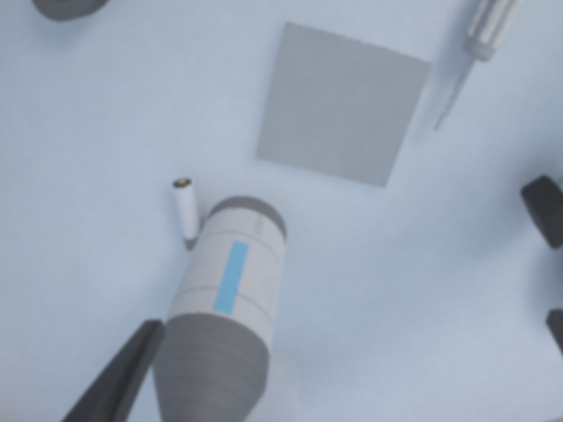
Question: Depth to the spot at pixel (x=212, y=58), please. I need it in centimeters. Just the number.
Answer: 20.7

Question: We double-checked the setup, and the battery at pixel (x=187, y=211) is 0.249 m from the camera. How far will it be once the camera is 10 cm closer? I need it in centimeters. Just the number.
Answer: 14.9

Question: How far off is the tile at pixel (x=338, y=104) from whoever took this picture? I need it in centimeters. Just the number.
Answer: 21

